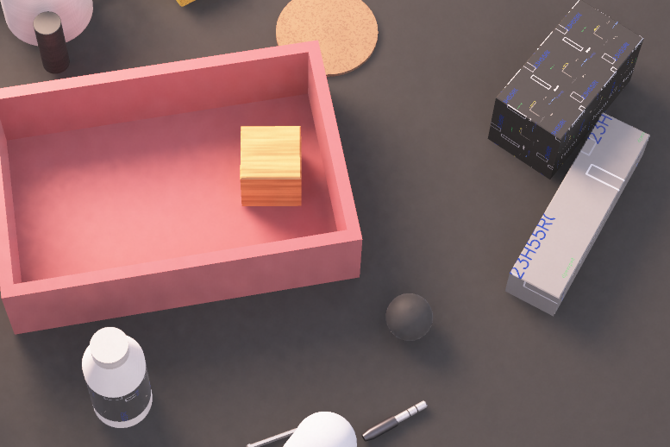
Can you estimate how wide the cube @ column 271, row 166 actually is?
0.05 m, roughly.

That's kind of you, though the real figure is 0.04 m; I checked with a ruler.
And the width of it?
That's given as 0.04 m.

